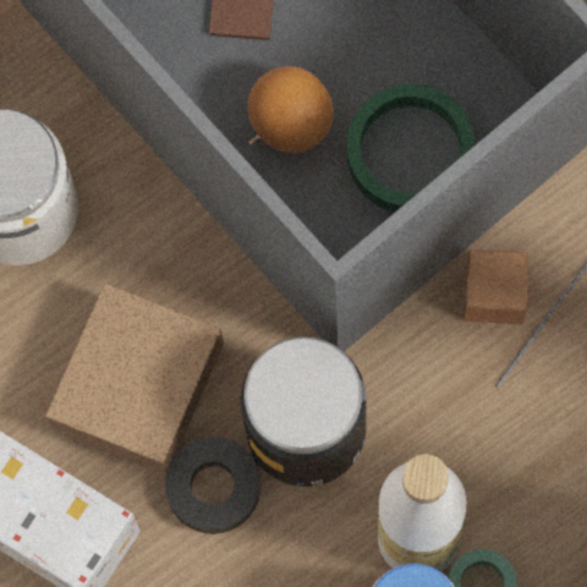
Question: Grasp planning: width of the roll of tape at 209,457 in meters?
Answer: 0.07 meters

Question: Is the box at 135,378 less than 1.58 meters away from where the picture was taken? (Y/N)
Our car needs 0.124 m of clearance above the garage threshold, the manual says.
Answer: N

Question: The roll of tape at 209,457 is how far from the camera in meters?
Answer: 2.13 meters

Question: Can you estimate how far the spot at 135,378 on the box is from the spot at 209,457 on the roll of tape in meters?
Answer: 0.08 meters

